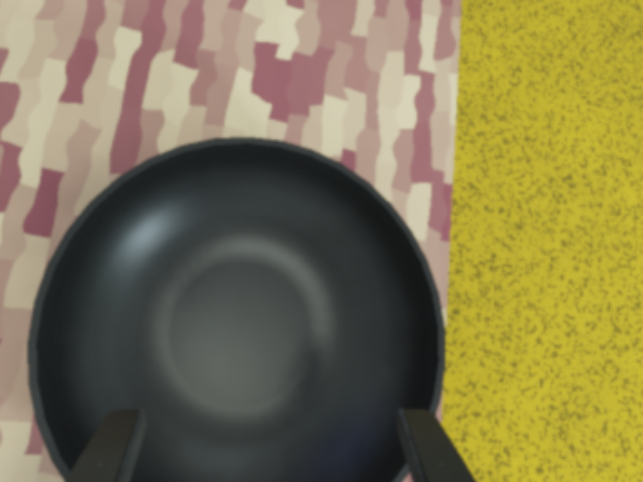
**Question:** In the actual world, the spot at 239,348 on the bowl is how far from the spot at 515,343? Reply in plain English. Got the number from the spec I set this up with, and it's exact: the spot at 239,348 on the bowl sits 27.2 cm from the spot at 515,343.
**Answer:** Straight-line distance, the spot at 239,348 on the bowl to the spot at 515,343: 27.2 cm.

